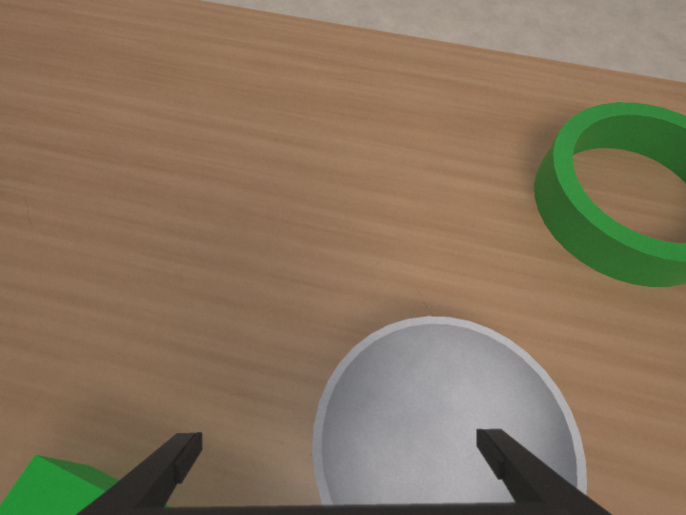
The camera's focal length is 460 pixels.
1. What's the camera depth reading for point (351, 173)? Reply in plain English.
Close to 0.241 m.
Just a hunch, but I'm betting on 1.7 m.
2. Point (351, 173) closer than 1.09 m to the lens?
Yes.
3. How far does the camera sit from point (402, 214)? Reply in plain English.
The camera is 0.228 m from point (402, 214).
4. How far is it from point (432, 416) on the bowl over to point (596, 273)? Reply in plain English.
That's roughly 0.107 m.
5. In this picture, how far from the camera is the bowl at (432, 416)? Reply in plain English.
Approximately 0.177 m.
